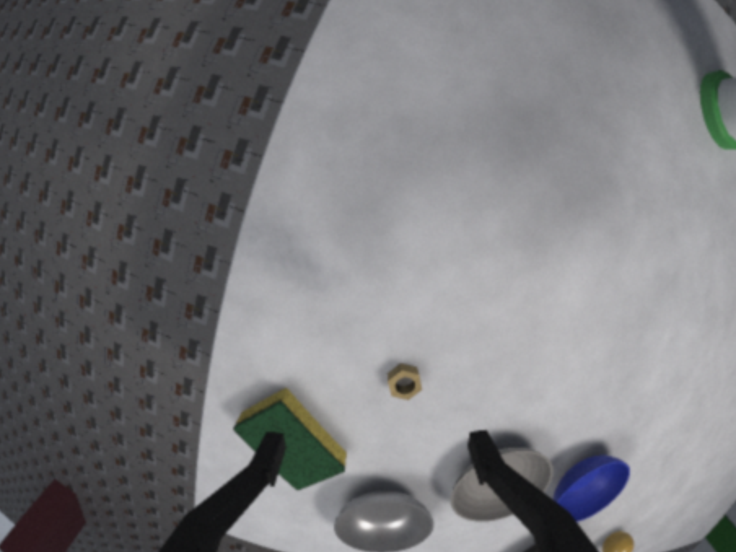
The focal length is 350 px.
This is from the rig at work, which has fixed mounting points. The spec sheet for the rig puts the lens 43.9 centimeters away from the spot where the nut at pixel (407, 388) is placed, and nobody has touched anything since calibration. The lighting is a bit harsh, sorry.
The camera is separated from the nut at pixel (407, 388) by 43.9 centimeters.
